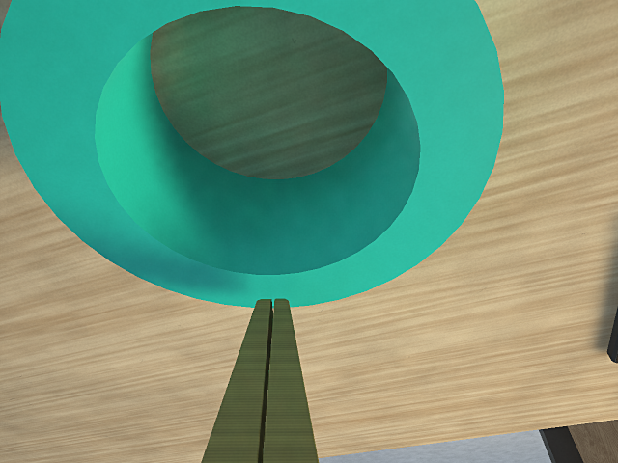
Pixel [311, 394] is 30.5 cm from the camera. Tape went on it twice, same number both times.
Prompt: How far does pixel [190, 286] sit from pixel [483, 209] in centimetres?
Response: about 12.4 cm

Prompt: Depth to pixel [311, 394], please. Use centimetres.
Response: 30.5 cm

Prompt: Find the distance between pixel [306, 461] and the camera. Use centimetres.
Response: about 8.5 cm

